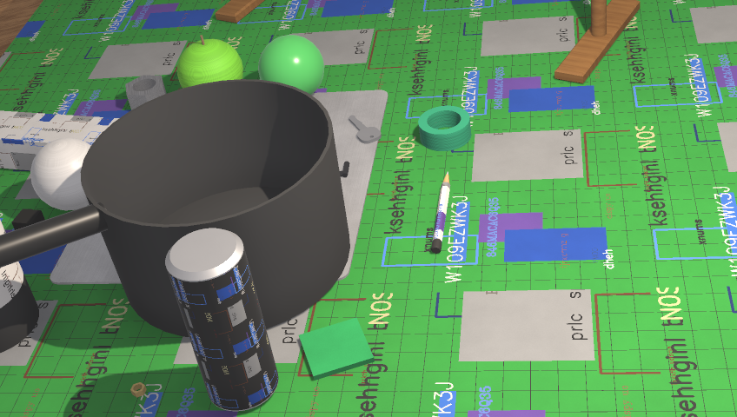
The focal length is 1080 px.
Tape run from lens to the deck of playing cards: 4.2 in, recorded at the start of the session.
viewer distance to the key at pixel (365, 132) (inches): 40.8
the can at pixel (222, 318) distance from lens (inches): 28.4
